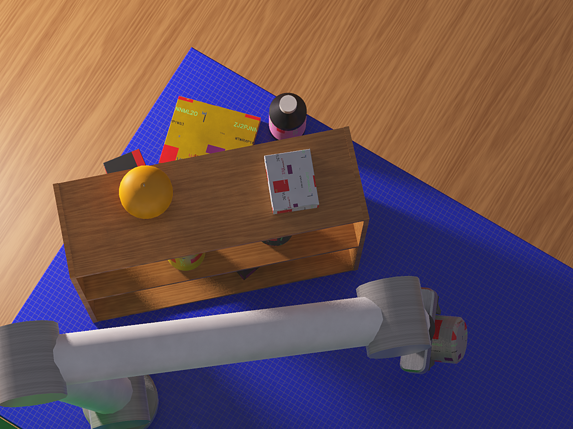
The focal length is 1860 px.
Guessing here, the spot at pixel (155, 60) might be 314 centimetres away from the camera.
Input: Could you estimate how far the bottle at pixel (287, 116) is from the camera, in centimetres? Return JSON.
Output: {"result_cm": 326}
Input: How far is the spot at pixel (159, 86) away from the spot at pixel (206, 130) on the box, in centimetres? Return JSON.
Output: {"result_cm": 84}
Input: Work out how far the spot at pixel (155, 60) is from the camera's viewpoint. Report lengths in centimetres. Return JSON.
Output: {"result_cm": 419}
